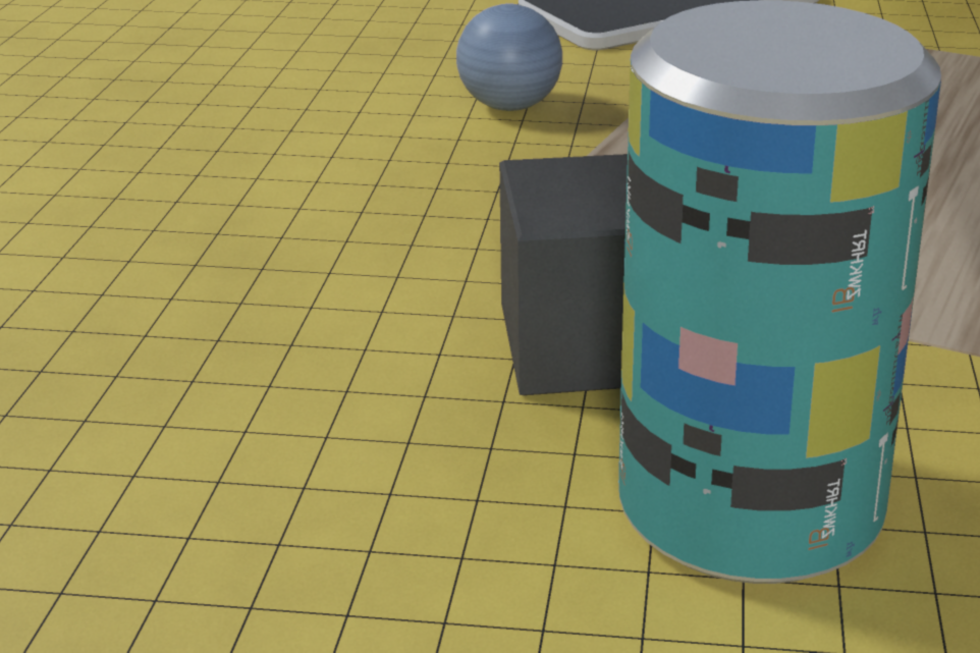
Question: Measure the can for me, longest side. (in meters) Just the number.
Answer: 0.132

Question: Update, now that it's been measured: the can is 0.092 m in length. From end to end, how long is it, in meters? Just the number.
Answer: 0.092

